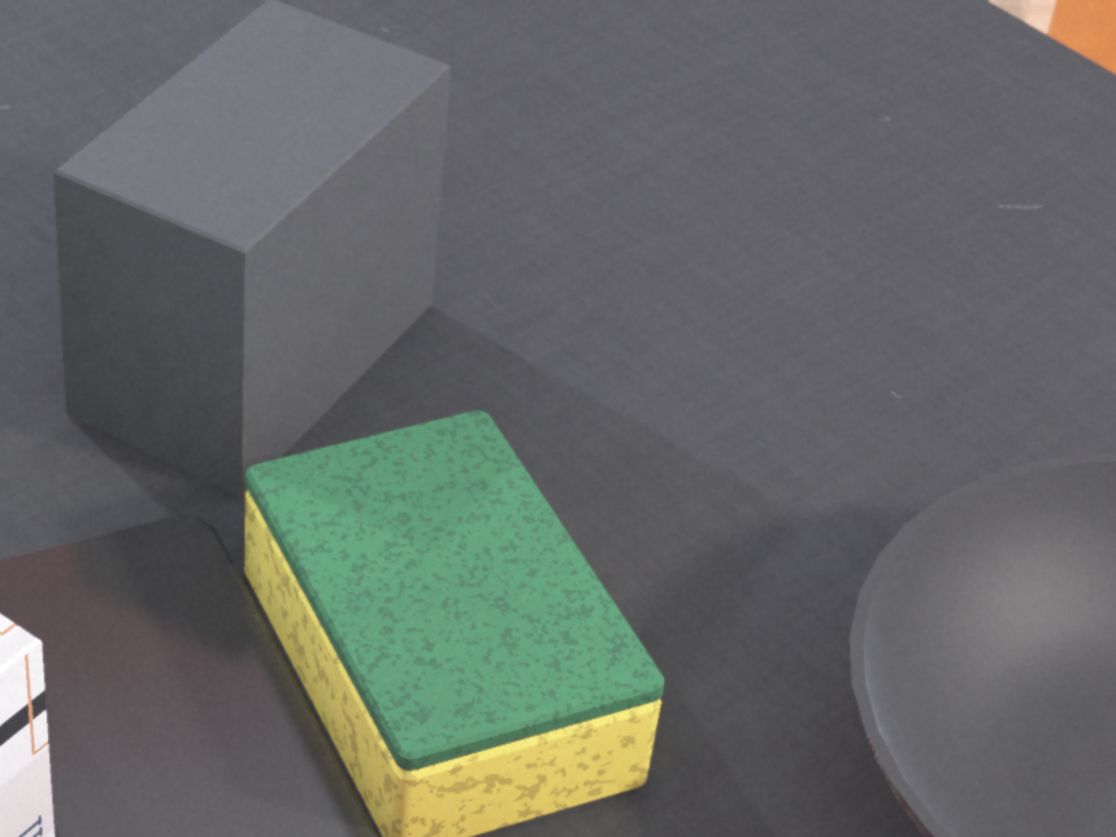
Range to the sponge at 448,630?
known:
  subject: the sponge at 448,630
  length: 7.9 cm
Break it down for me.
Real size: about 7.9 cm, as given
Edge pixels: (357, 440), (551, 811)
Size in the image = sqrt((551 - 357)^2 + (811 - 440)^2) = 419 px
Focal length: about 2470 px
Distance from the camera = focal length * real size / size in the image = 2470 * 7.9 / 419 = 46.6 cm
